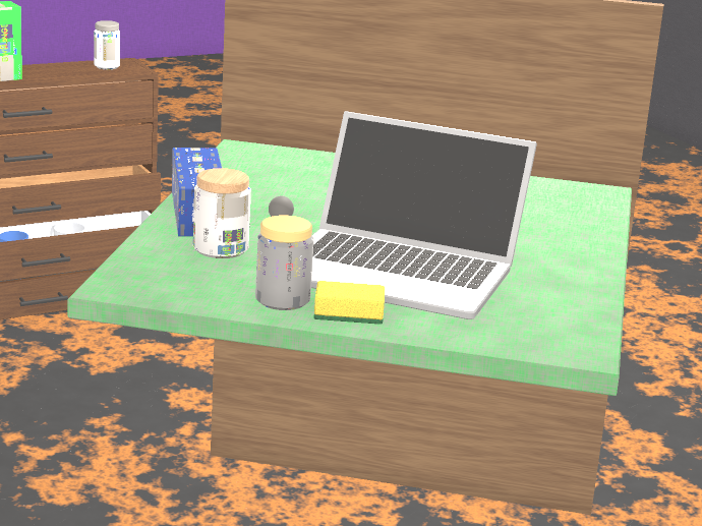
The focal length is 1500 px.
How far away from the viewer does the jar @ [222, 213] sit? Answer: ~214 cm
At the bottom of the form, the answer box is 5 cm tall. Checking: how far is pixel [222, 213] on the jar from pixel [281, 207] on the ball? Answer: ~18 cm
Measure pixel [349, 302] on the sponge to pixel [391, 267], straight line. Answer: ~18 cm
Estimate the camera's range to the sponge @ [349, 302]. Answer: ~198 cm
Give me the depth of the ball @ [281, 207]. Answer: ~230 cm
